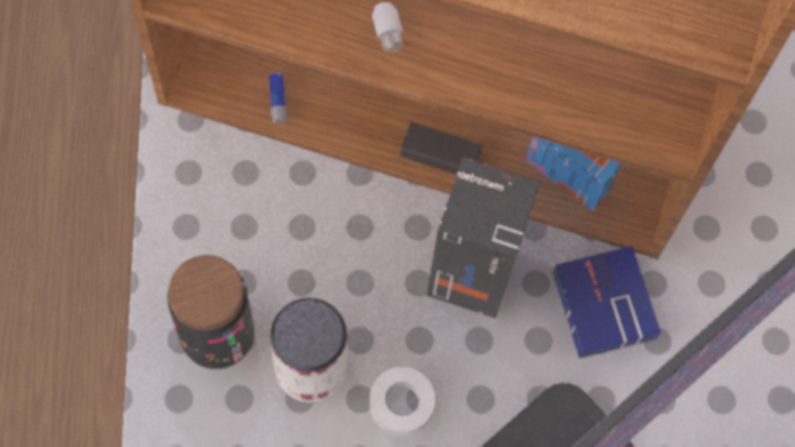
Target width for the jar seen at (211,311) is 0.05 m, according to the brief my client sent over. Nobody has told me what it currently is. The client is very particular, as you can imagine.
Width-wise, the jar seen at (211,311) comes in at 0.07 m.
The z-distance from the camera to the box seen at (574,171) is 1.51 m.
